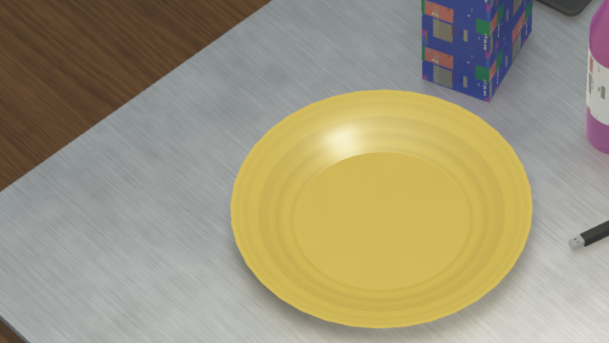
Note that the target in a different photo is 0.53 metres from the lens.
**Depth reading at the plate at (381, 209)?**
about 3.01 metres

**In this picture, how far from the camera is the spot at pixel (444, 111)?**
about 3.05 metres

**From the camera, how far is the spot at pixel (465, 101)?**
about 3.09 metres

